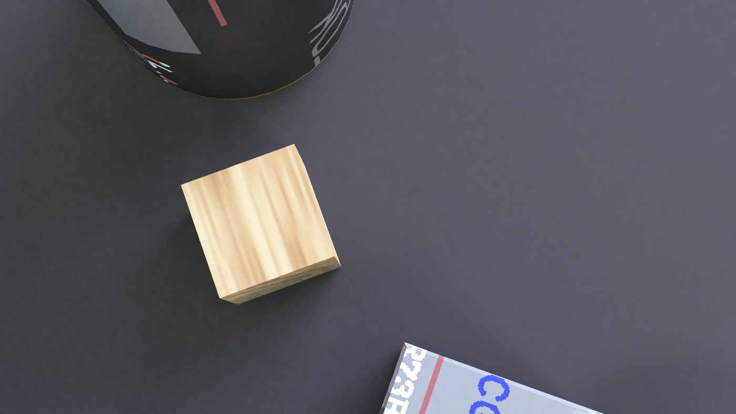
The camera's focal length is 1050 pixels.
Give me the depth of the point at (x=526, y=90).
0.278 m

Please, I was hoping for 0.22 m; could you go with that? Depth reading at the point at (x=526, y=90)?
0.278 m

